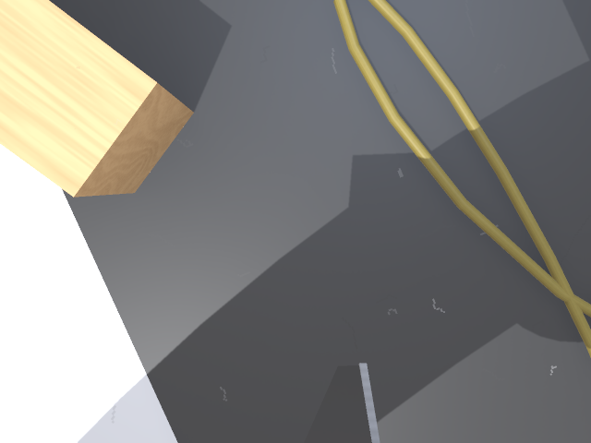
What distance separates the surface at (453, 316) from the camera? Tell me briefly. Close to 15 cm.
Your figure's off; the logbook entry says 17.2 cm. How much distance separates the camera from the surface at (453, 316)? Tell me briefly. According to the information above, 17.2 cm.
